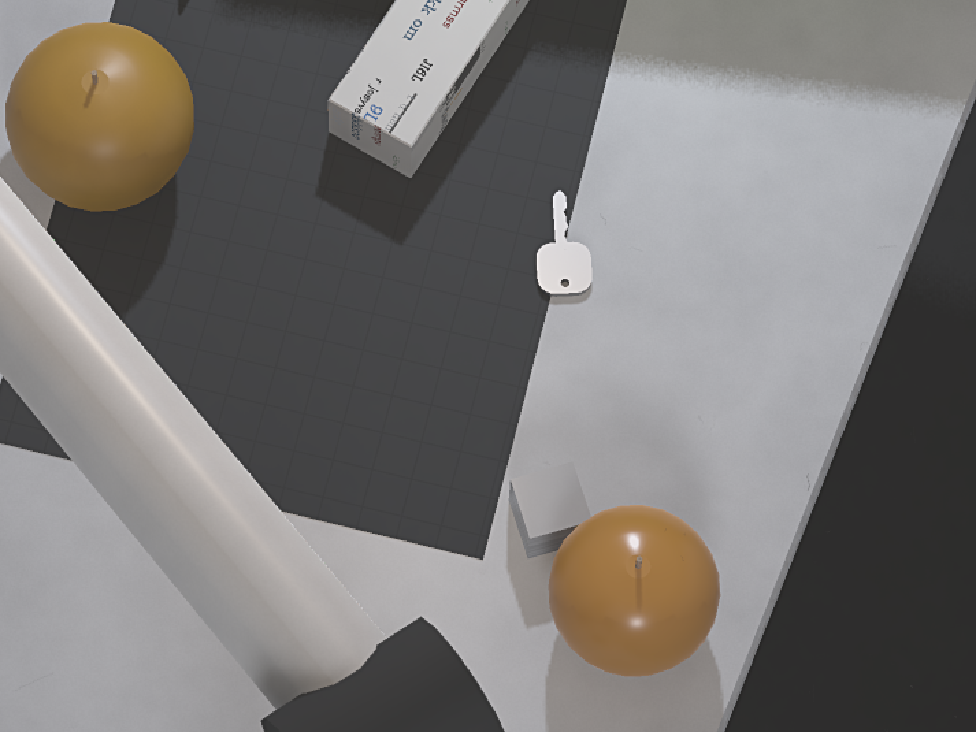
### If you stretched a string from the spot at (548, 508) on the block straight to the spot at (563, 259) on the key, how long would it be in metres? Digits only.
0.13

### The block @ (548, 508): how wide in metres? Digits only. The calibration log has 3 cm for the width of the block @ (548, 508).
0.03

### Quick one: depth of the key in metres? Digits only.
2.16

